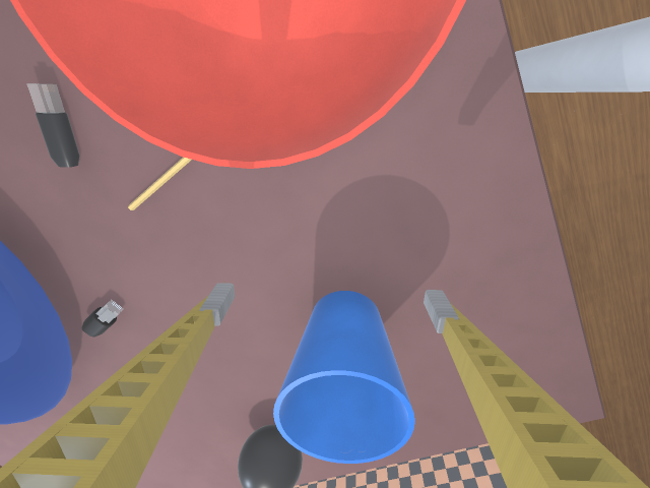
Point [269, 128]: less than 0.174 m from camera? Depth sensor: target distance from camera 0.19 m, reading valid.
No.

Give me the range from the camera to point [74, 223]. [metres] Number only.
0.272

